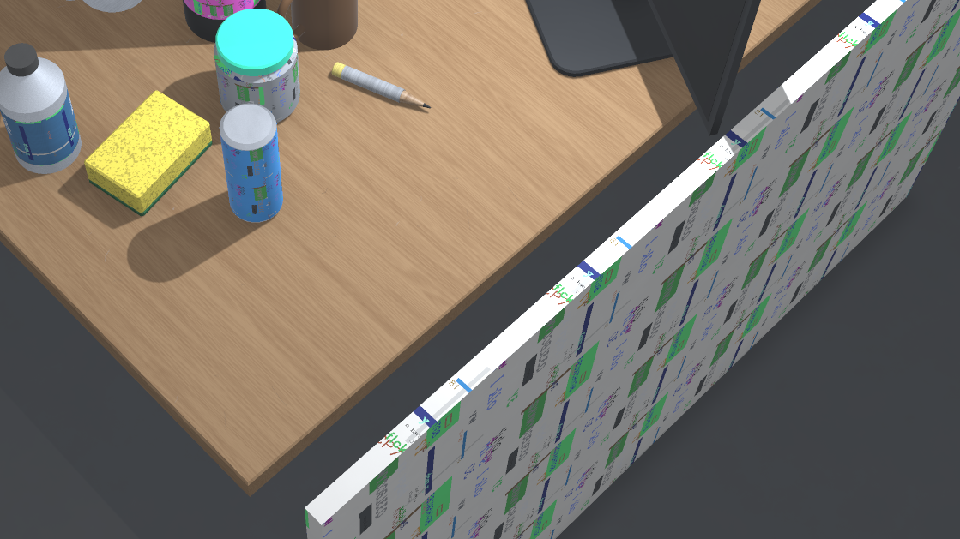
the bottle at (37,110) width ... 0.07 m
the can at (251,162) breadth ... 0.05 m
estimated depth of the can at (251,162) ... 1.46 m
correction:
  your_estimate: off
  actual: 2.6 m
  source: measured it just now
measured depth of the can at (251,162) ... 2.6 m
